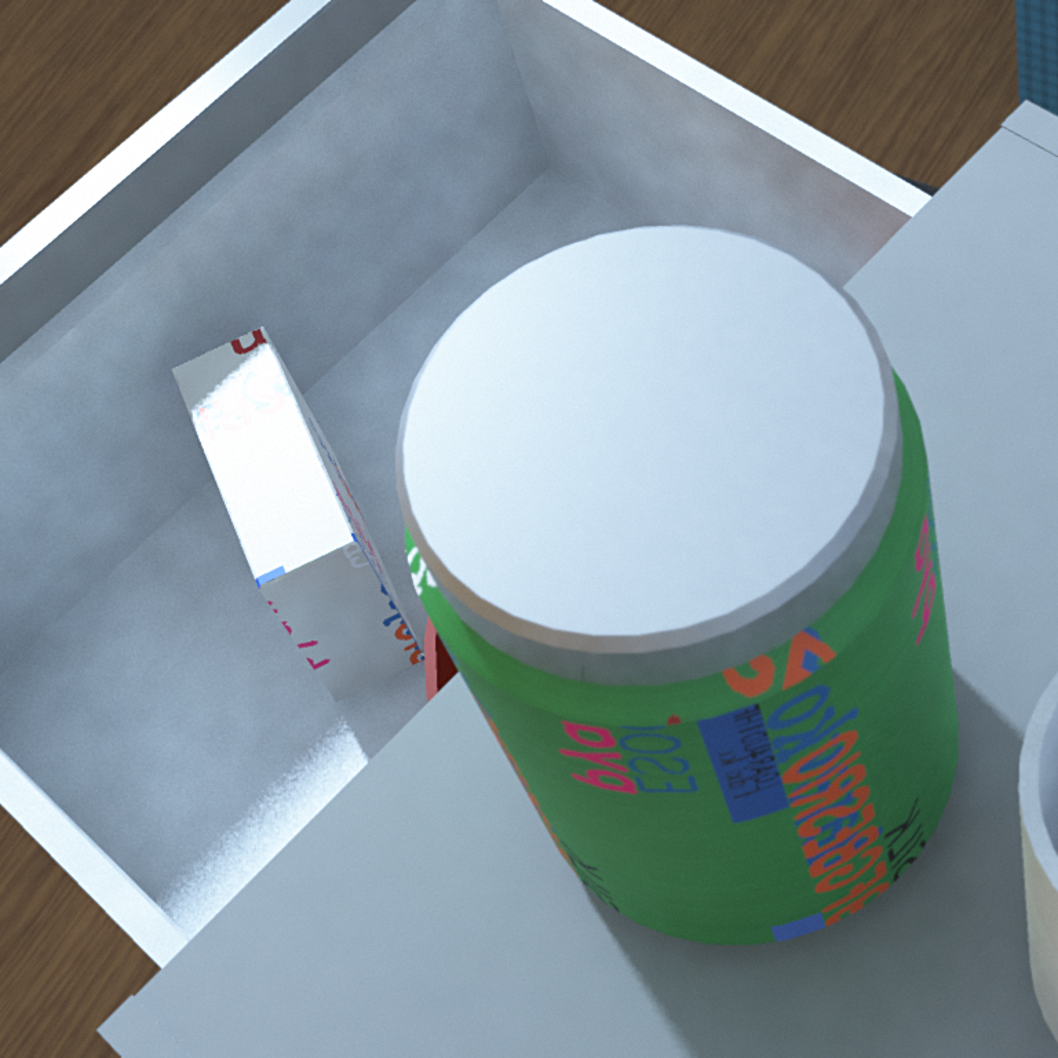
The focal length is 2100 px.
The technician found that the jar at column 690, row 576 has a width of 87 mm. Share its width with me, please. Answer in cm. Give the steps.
Real size = 8.7 cm (from the question)
There's nothing to calculate: the width is 8.7 cm.
